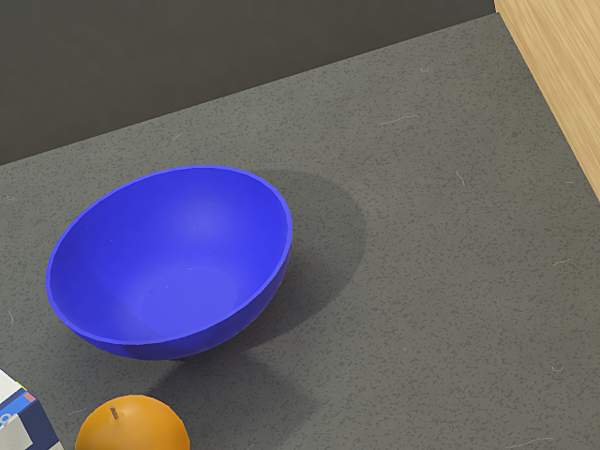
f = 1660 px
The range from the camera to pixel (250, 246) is 44 inches.
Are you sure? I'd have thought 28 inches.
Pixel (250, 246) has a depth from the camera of 44 inches.
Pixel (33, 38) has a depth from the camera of 53 inches.
